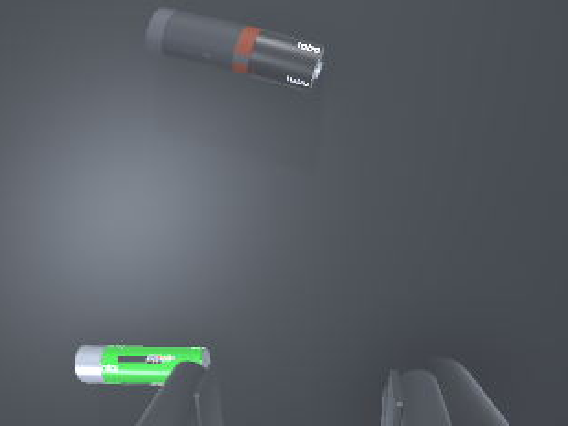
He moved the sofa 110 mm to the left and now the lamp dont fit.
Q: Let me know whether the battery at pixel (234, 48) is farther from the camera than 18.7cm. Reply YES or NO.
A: NO
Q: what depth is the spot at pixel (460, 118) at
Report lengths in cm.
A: 17.7
